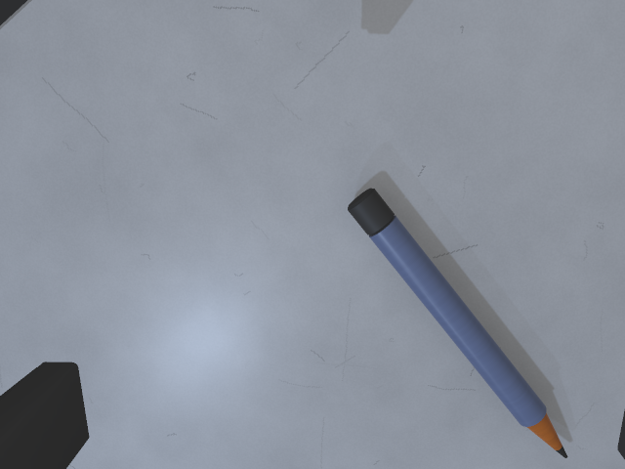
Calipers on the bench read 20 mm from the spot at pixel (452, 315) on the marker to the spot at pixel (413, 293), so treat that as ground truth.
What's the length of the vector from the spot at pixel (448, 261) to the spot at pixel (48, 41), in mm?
179
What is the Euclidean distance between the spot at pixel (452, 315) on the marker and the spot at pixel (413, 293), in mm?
20
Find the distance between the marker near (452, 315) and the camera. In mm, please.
202
